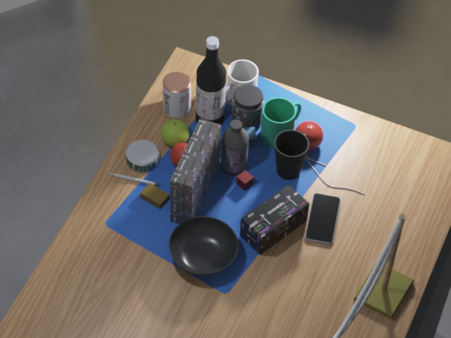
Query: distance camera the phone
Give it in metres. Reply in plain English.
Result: Depth: 3.16m.
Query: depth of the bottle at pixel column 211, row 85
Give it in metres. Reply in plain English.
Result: Somewhere near 3.19m.
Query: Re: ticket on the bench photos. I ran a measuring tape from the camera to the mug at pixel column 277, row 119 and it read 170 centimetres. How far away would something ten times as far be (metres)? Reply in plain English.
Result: It works out to 17m.
